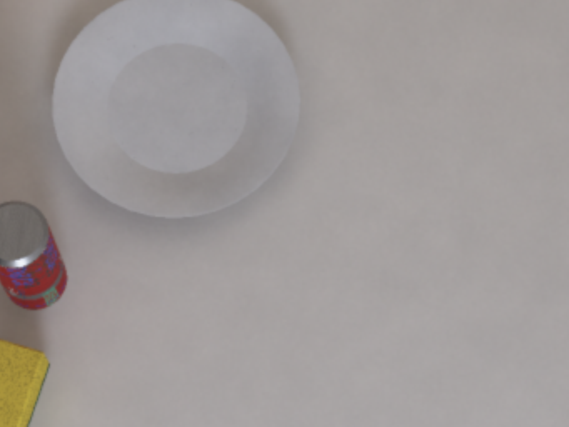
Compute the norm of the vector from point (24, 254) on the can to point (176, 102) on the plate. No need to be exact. ~24 cm
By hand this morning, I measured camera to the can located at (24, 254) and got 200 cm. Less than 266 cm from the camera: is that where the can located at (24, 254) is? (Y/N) Y
